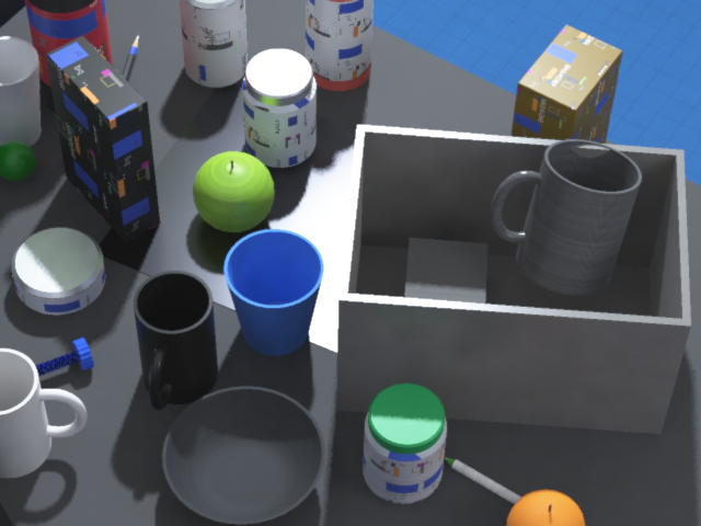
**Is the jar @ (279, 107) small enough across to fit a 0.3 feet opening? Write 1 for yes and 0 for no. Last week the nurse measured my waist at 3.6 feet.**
1

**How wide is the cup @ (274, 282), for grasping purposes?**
Approximately 0.3 feet.

